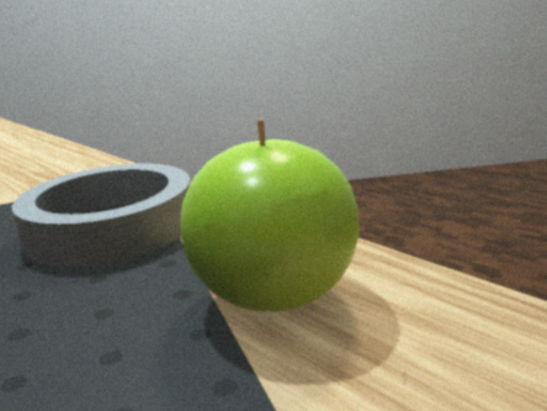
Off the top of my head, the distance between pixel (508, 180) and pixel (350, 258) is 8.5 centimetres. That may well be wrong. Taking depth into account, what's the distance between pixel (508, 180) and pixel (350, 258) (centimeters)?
271.6 centimetres

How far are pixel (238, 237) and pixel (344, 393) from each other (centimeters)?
6.2 centimetres

